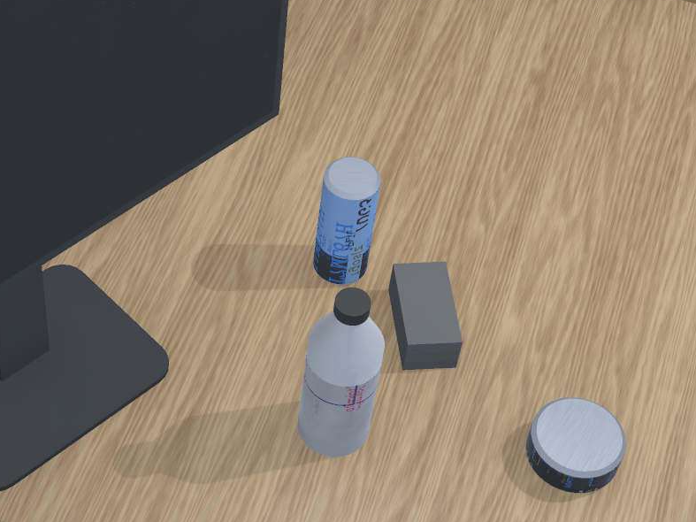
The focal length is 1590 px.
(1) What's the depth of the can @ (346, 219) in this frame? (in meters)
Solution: 1.48m
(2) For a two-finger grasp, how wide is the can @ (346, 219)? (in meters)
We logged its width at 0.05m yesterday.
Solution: 0.05m
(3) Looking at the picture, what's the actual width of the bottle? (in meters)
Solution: 0.06m
